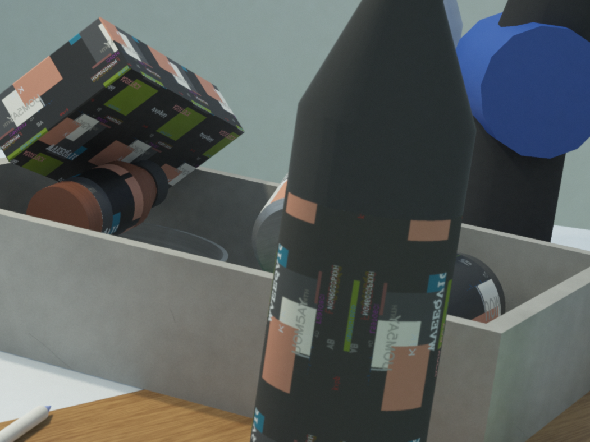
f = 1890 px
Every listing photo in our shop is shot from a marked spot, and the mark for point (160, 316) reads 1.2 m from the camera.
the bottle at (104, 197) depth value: 1.32 m.
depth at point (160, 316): 1.2 m.
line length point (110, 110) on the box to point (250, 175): 3.96 m.
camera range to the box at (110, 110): 1.32 m.
